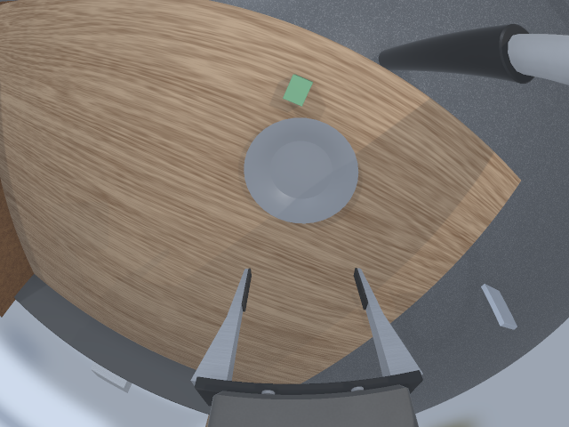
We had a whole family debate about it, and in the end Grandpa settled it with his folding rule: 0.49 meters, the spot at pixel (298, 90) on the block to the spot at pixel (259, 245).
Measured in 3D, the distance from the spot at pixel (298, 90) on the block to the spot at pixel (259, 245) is 0.49 meters.
